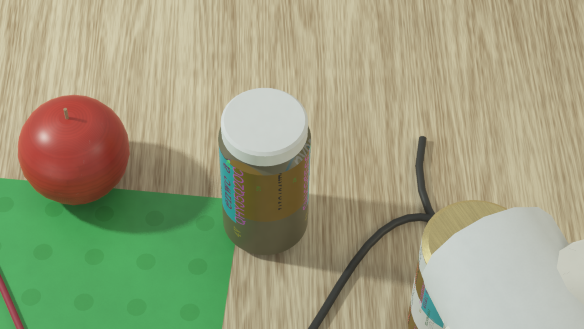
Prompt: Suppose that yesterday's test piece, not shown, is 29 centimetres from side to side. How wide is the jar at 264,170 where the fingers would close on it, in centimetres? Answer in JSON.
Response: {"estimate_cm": 6}

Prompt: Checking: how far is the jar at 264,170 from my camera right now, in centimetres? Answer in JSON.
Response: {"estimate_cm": 82}

